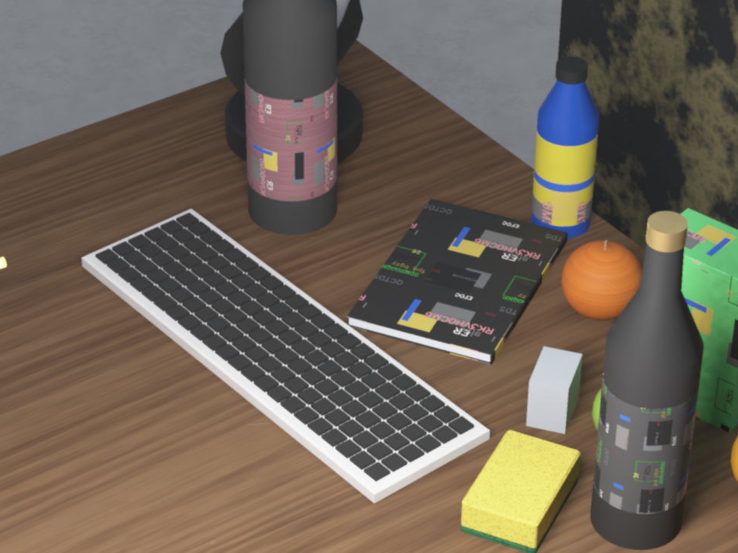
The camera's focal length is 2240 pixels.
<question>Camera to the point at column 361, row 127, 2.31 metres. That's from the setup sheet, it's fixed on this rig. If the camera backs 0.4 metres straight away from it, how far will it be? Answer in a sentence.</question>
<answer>That comes to 2.71 metres.</answer>
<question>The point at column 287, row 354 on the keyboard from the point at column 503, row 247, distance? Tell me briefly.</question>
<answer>Straight line: 0.27 metres.</answer>
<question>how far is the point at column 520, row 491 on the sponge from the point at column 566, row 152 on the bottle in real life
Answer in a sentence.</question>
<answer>It comes to 0.42 metres.</answer>
